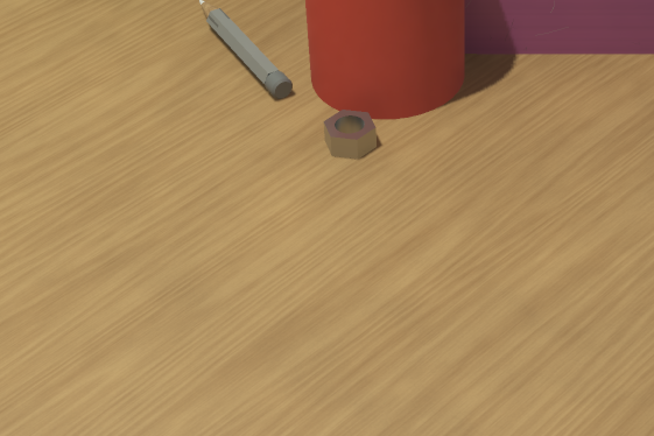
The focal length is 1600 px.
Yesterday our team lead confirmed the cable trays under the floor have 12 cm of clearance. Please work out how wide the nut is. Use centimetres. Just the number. 2.1
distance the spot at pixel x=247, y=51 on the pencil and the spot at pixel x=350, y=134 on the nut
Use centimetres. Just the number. 7.9
